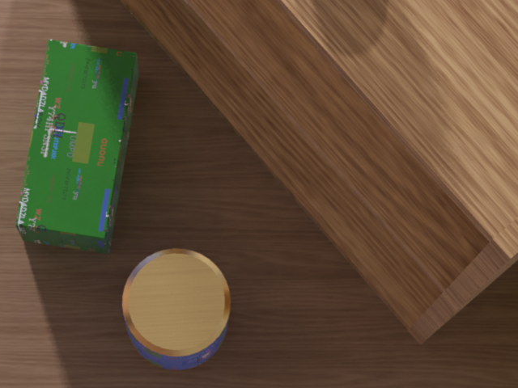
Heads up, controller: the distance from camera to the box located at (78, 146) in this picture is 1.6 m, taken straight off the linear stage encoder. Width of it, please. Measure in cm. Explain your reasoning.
Distance ~ 160.0 cm (from the question)
Opposite edges: (30, 138), (125, 154)
Apparent span = sqrt((125 - 30)**2 + (154 - 138)**2) = 96 px
Focal length ~ 2190 px
Actual span = distance * apparent span / focal length = 160.0 * 96 / 2190 = 7.0 cm
